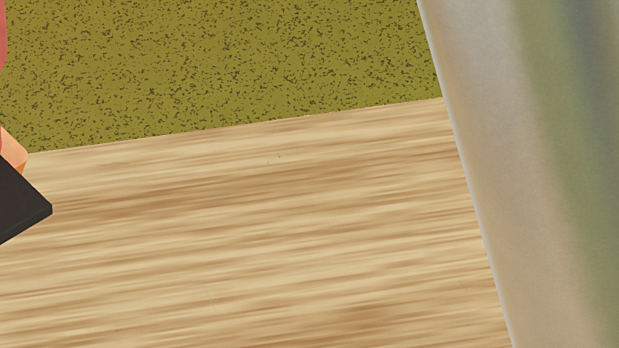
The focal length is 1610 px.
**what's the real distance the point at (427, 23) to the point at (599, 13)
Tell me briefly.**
Looks like 5.1 centimeters.

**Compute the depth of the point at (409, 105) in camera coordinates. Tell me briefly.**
The depth is 108.4 centimeters.

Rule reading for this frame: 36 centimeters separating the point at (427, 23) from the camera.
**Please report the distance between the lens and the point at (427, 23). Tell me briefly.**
The stated value is 36 centimeters.

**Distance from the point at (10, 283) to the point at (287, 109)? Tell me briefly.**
I get 99.1 centimeters.

